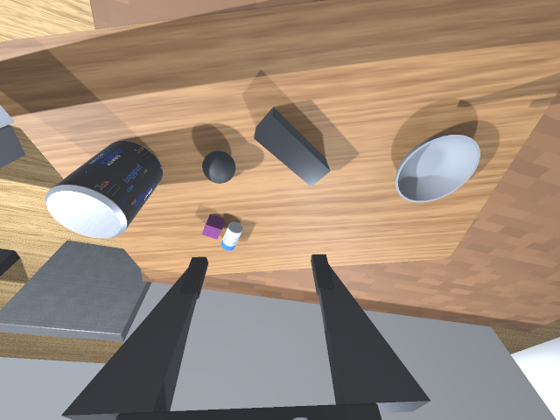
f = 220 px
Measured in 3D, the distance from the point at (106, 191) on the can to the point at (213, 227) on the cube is 160 millimeters.
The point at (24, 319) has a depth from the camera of 1210 millimeters.
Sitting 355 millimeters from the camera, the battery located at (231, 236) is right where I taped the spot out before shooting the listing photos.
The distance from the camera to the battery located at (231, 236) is 355 millimeters.
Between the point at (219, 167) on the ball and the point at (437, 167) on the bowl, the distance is 289 millimeters.
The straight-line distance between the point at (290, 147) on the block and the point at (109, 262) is 1743 millimeters.
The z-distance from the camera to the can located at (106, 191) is 210 millimeters.
